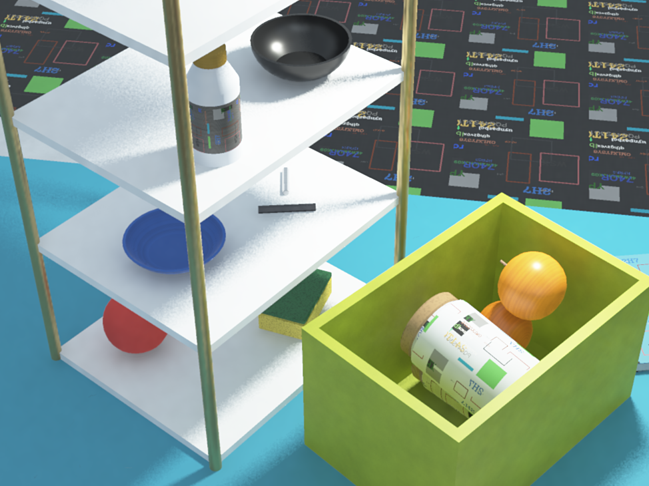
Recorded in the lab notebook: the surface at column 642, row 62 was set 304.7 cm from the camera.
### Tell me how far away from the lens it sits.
304.7 cm.

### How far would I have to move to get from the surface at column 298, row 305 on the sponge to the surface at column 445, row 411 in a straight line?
Straight line: 20.6 cm.

